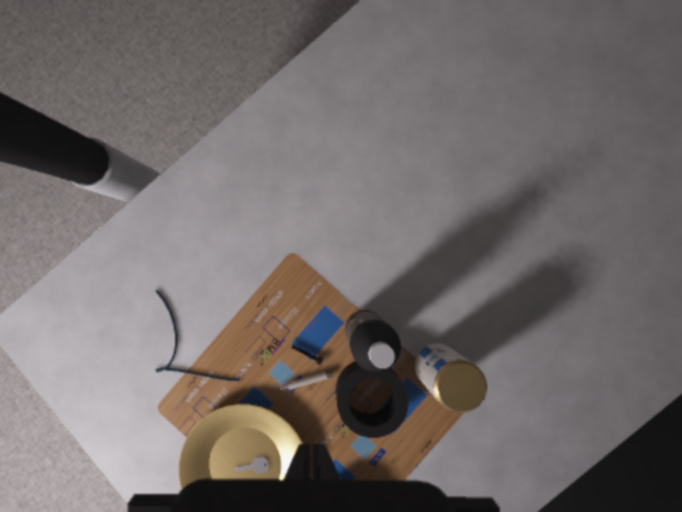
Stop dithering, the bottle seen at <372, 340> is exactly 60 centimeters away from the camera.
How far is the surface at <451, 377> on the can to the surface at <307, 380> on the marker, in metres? 0.291 m.
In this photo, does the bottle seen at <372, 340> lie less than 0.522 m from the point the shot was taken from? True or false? False.
